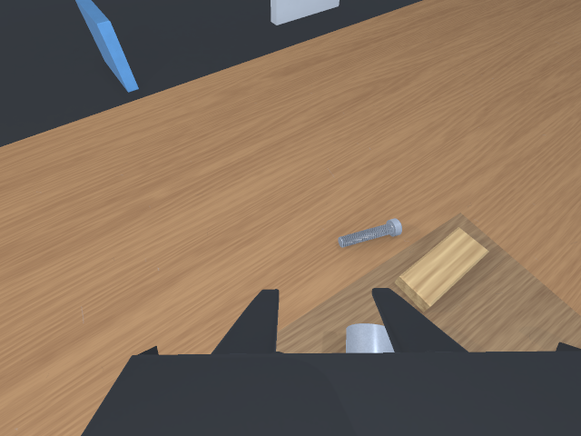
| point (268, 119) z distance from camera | 291 millimeters |
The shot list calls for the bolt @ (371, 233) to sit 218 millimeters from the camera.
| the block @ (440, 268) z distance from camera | 191 millimeters |
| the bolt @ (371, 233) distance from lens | 209 millimeters |
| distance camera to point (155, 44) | 2156 millimeters |
